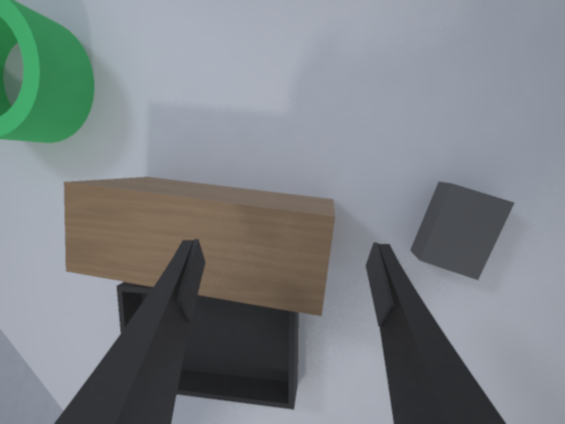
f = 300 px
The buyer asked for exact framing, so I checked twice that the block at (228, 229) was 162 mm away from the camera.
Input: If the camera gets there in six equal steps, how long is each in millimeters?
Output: 27 mm
